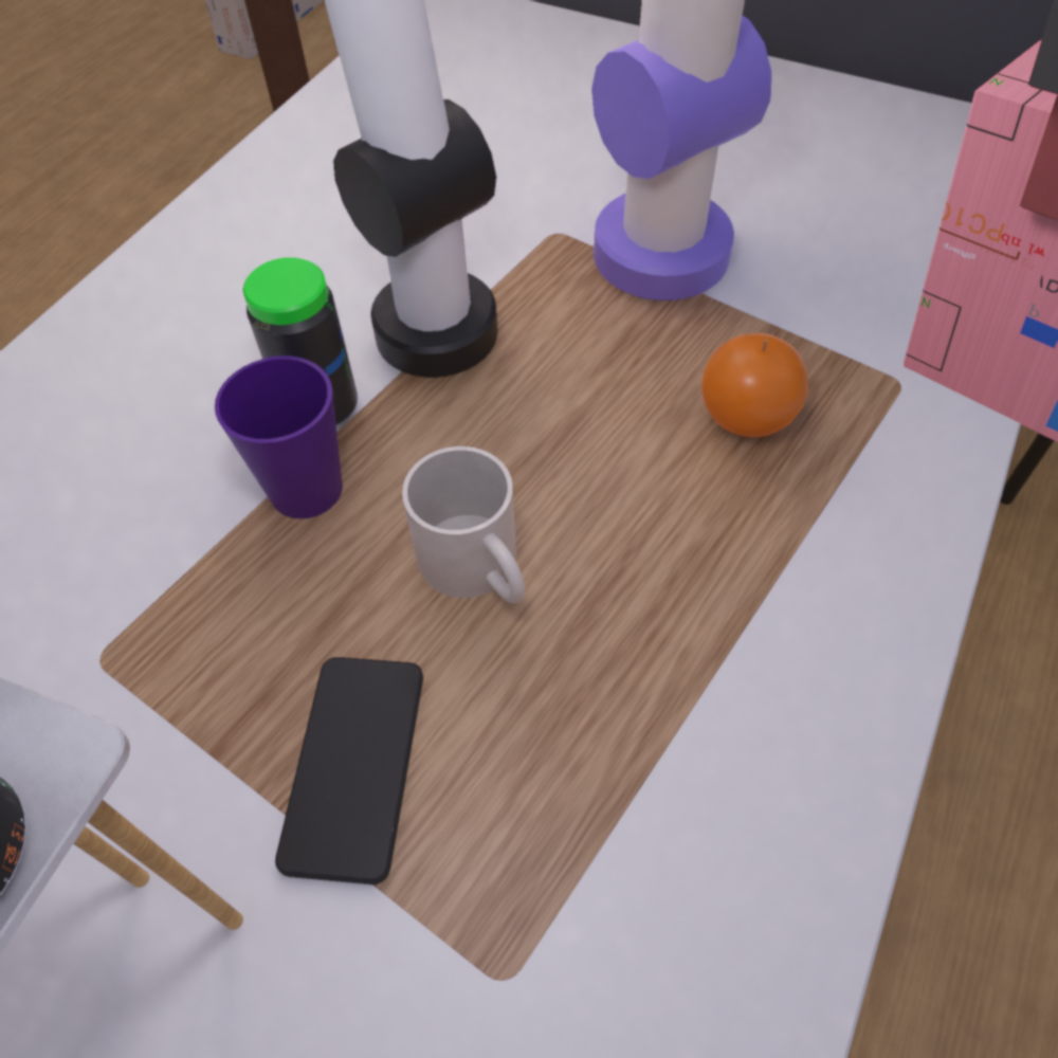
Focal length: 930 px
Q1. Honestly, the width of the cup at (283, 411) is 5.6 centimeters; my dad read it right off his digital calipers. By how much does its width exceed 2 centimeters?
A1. 3.6 centimeters

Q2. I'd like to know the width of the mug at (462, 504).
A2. 5.2 centimeters

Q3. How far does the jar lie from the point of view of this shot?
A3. 50.4 centimeters

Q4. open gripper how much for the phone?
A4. 5.3 centimeters

